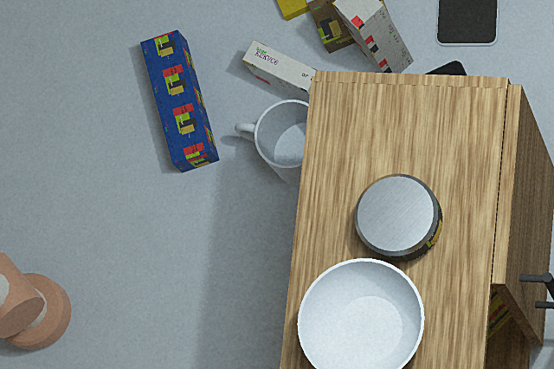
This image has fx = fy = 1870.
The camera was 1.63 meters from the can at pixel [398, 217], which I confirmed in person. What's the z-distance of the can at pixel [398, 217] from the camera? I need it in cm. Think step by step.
Depth ≈ 163.0 cm (as stated)
Answer: 163.0 cm
